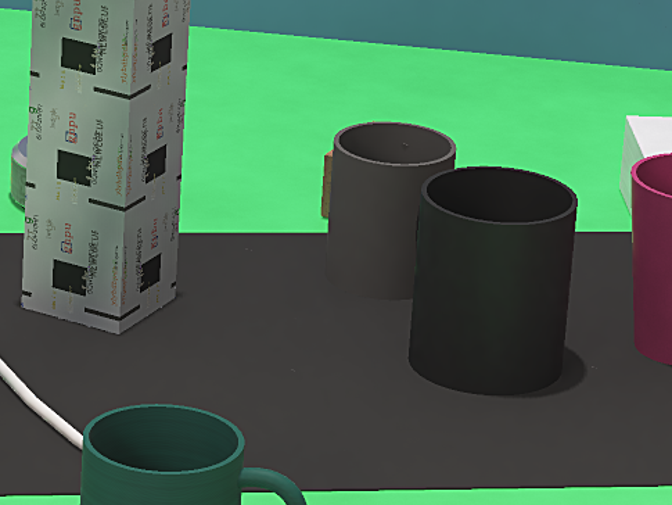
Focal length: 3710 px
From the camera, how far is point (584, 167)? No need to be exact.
Approx. 248 centimeters
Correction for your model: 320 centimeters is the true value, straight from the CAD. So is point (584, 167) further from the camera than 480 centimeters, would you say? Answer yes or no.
No
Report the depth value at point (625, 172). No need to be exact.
Approx. 313 centimeters
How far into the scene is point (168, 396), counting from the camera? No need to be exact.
Approx. 271 centimeters
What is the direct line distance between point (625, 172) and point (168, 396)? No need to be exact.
Approx. 58 centimeters
